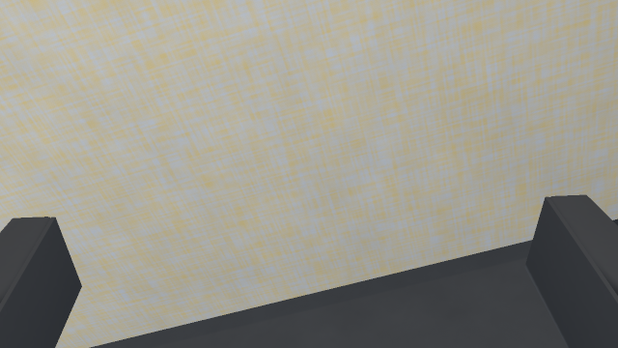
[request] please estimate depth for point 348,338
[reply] 58.4 centimeters
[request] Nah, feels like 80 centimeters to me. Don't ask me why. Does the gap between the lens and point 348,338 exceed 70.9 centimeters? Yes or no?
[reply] no
